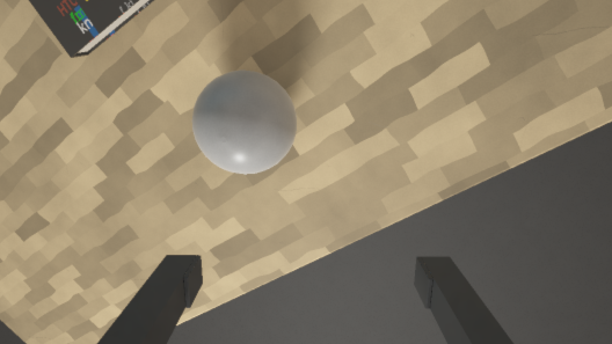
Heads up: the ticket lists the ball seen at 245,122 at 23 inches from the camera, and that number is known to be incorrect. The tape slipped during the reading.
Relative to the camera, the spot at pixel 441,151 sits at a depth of 10 inches.
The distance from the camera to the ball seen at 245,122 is 9 inches.
